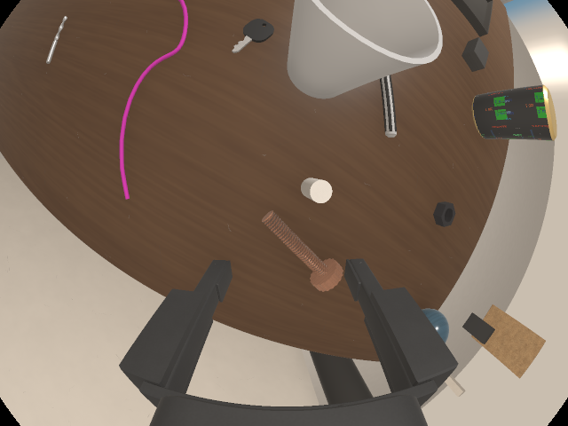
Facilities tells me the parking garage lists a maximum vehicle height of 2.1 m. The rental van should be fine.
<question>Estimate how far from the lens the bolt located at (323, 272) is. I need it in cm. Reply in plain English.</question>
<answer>The distance from the camera to the bolt located at (323, 272) is 16.8 cm.</answer>
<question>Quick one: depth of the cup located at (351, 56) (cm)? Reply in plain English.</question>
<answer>The cup located at (351, 56) sits 7.1 cm from the camera.</answer>
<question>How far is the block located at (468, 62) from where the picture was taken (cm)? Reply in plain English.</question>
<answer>The block located at (468, 62) sits 16.3 cm from the camera.</answer>
